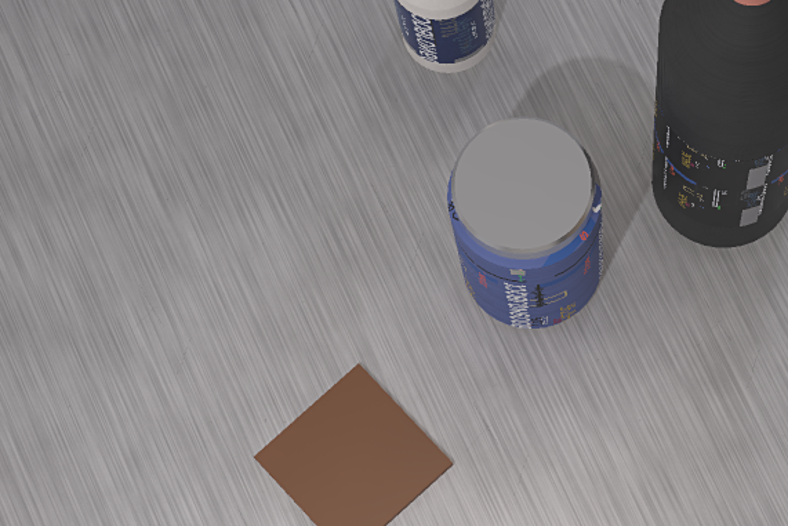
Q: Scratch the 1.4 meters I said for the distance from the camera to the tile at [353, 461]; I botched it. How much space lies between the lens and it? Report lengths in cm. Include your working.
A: Physical span ≈ 8.3 cm
Edges: (301, 507), (404, 414)
Apparent span = sqrt((404 - 301)^2 + (507 - 414)^2) = 139 px
Focal length ≈ 2230 px
Distance = focal length * physical span / apparent span = 2230 * 8.3 / 139 = 133.2 cm
